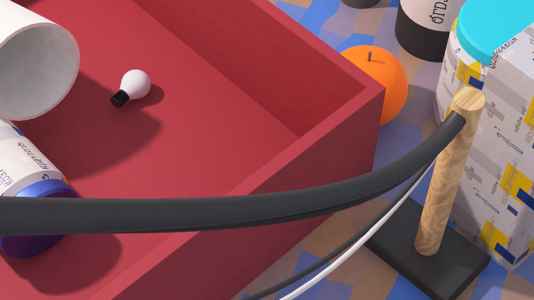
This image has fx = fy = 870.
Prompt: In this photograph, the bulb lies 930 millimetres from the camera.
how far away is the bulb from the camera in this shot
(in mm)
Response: 930

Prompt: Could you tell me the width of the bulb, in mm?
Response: 27

